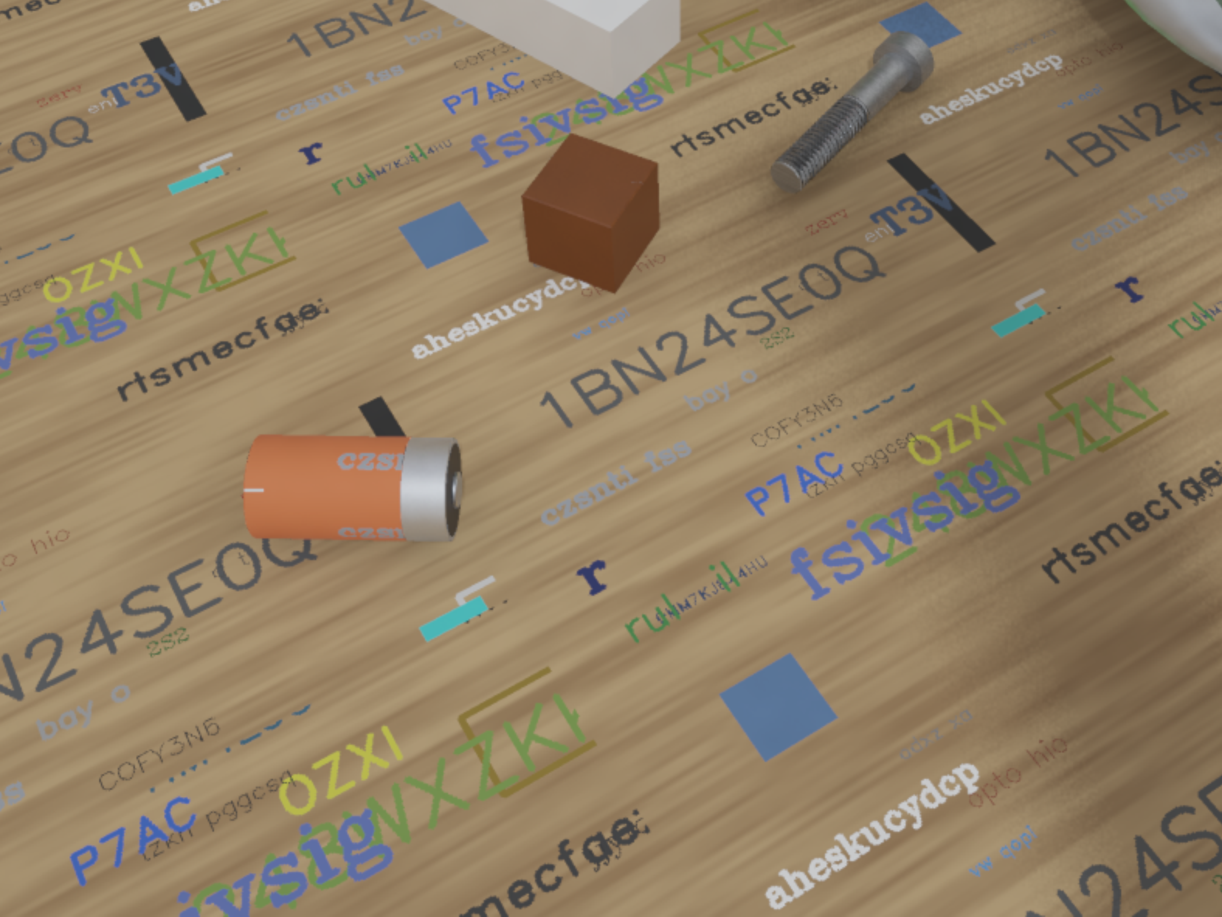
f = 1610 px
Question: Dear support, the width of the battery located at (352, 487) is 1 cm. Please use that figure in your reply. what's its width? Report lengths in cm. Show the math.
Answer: Physical span: about 1.0 cm (from the question)
So the width is 1.0 cm.
